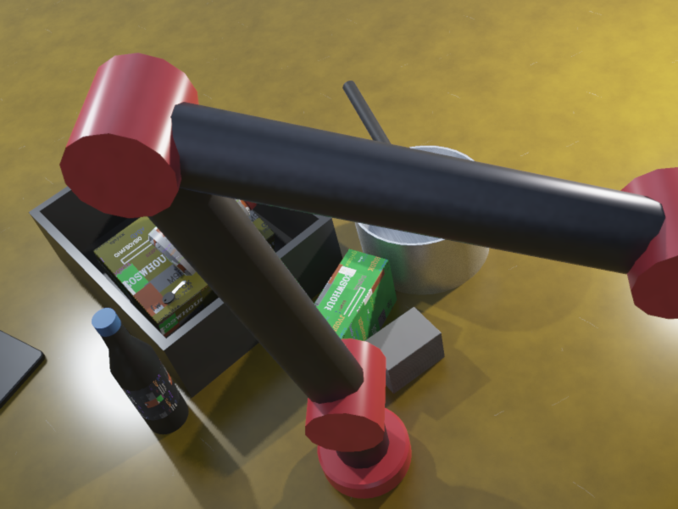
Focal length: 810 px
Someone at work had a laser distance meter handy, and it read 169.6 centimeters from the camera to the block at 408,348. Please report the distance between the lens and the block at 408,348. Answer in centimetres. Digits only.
169.6

